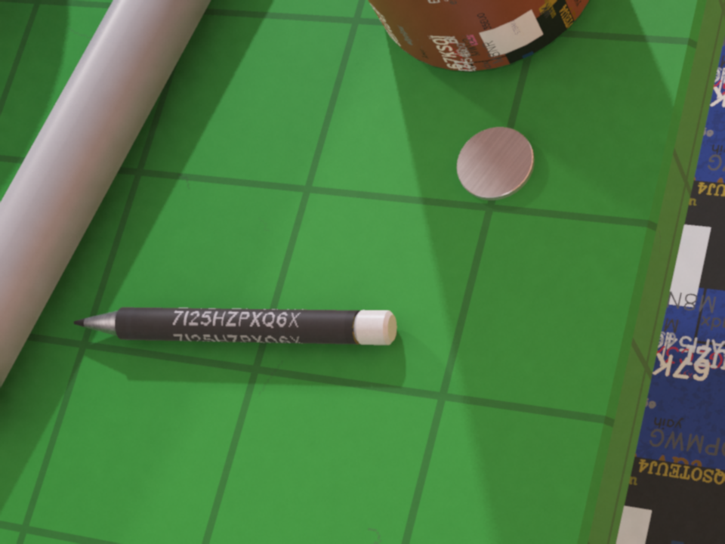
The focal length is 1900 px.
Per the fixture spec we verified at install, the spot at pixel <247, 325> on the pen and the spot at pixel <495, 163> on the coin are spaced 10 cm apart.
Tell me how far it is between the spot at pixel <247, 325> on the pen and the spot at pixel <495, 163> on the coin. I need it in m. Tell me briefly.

I get 0.1 m.

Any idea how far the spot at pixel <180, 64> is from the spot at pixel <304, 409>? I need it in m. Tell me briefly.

Straight line: 0.152 m.

